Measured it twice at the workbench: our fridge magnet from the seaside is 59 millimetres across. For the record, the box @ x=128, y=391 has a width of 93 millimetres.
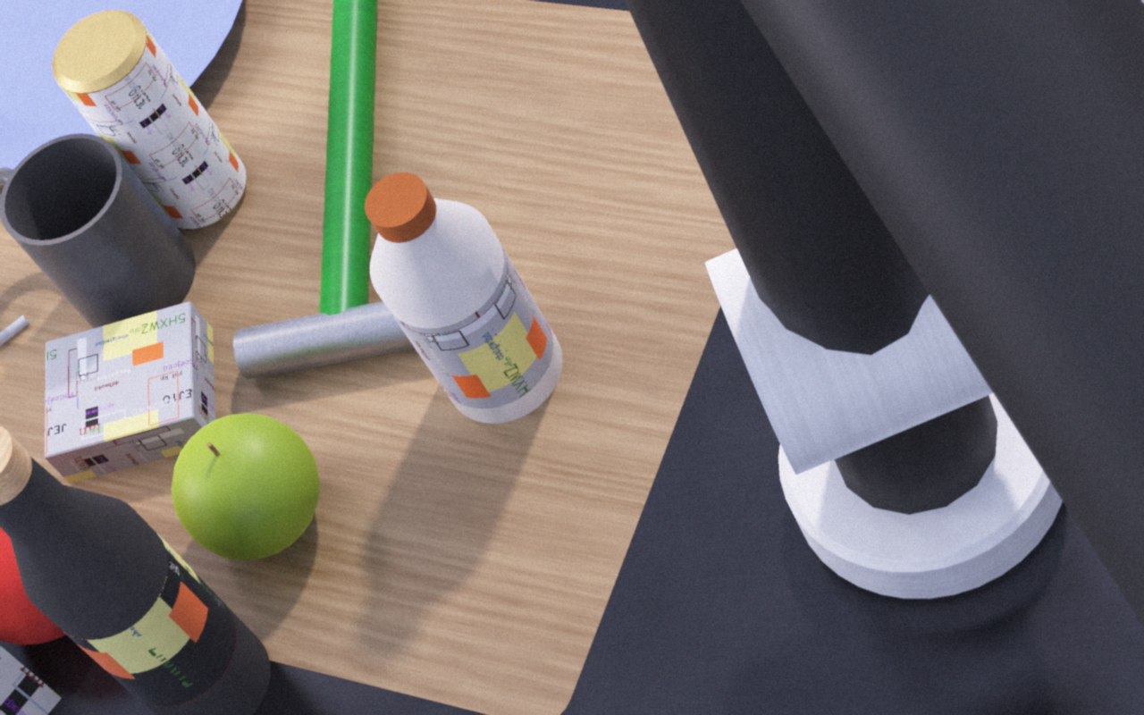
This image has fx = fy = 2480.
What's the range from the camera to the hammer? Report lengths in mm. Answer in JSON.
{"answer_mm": 1345}

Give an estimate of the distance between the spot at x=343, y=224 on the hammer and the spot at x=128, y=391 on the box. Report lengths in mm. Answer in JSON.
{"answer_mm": 146}

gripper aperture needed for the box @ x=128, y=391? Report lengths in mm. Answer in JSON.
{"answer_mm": 93}

